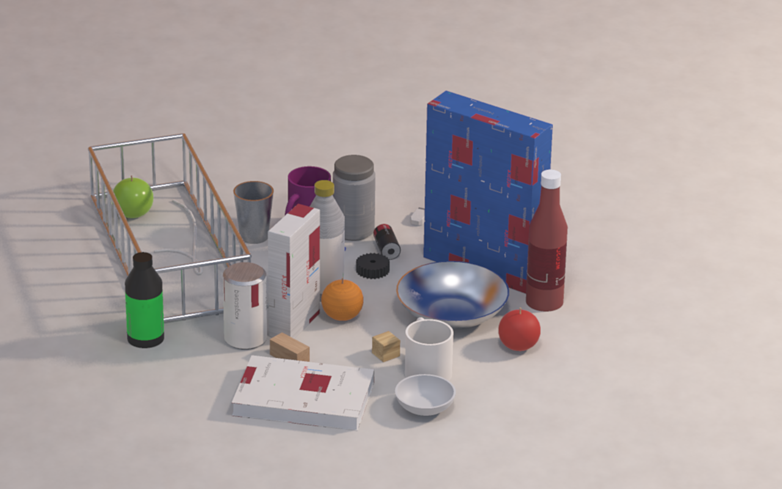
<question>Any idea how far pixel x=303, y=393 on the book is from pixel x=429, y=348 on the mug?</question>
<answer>About 0.2 m.</answer>
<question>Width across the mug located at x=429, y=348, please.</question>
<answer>About 0.07 m.</answer>
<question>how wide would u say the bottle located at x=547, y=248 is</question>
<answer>About 0.06 m.</answer>
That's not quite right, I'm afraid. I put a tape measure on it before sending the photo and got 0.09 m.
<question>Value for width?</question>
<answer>0.09 m.</answer>
